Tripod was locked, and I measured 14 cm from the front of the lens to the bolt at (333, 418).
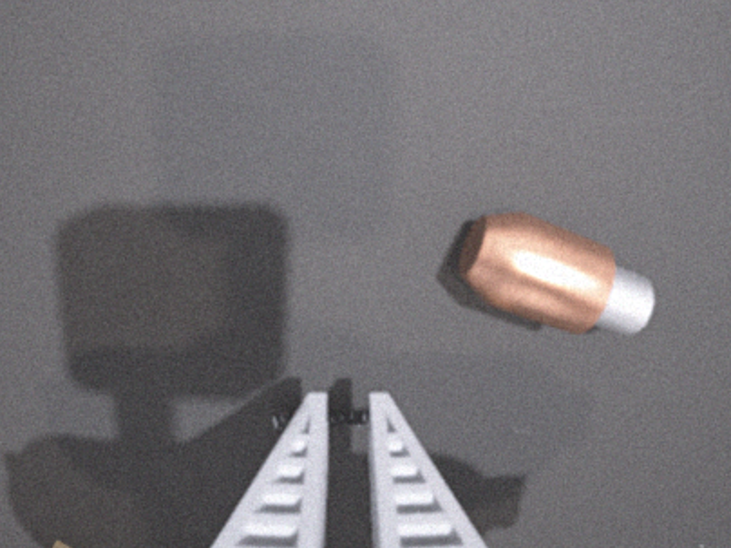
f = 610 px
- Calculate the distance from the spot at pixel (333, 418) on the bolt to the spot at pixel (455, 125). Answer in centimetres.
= 7.1
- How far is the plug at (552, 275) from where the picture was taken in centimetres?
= 11.1
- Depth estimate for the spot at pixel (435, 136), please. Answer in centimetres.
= 12.1
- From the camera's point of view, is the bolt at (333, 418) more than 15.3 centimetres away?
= no
